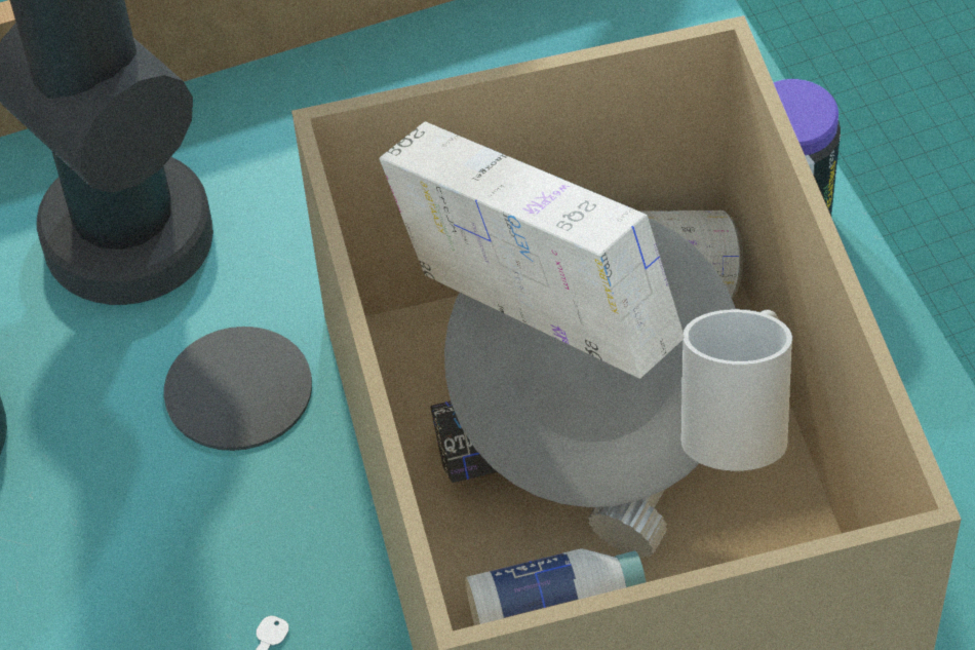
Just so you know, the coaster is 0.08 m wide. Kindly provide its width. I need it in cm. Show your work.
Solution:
True size ≈ 8.0 cm (your figure)
Answer: 8.0 cm
